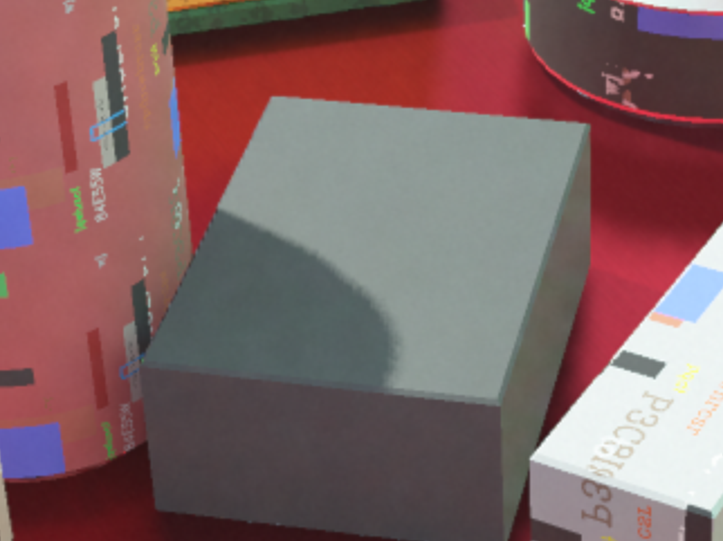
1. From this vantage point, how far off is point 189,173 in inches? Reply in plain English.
Estimated at 23.5 inches.
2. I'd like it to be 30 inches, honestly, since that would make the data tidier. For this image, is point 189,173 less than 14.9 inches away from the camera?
no
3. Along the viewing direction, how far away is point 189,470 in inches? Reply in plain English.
The depth is 19.6 inches.
